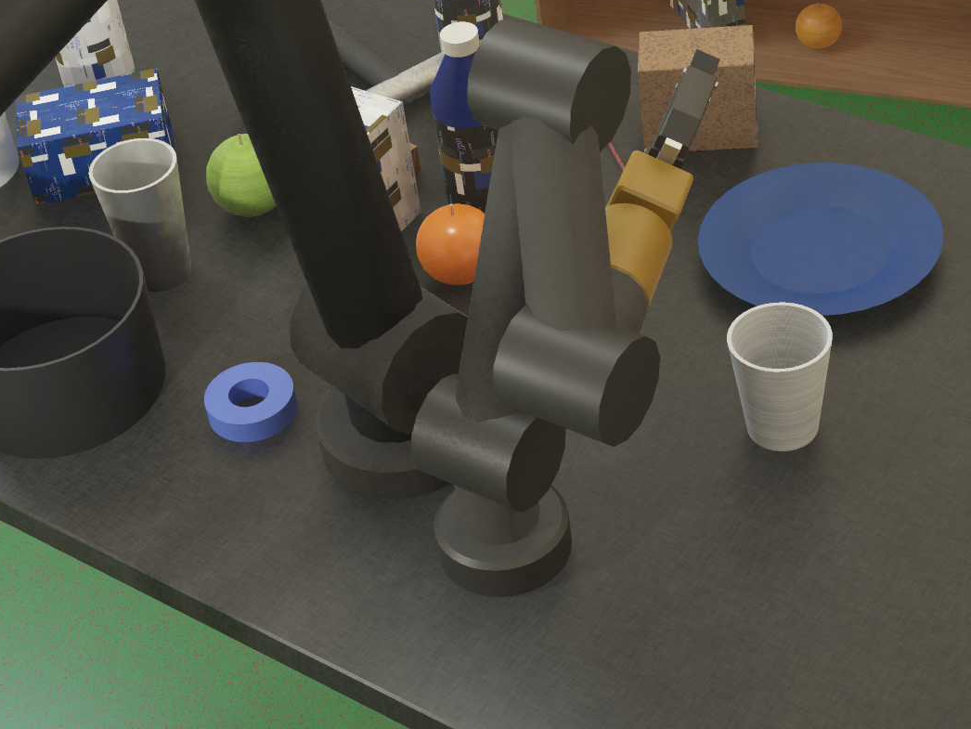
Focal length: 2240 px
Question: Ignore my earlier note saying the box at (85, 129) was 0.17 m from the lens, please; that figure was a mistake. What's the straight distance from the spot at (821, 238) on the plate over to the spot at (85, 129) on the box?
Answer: 0.63 m

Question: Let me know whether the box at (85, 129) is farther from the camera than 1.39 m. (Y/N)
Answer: Y

